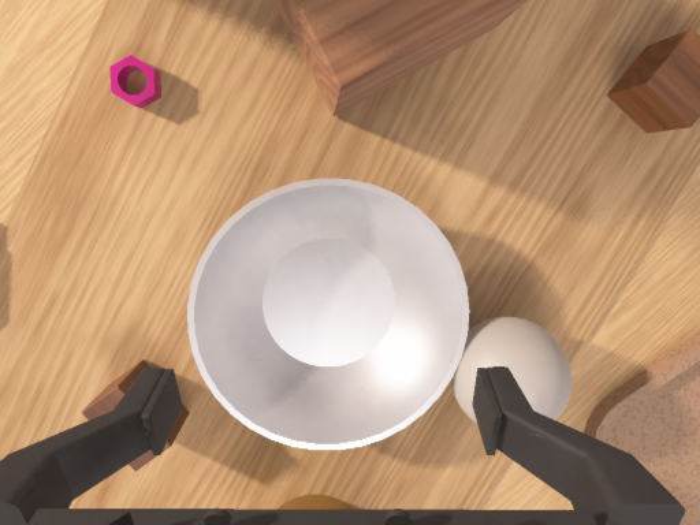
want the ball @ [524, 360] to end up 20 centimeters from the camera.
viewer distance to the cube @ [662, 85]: 21.5 centimeters
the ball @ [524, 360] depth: 21 centimeters
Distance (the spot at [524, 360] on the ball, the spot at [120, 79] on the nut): 22.2 centimeters
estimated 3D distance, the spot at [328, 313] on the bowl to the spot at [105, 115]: 14.5 centimeters
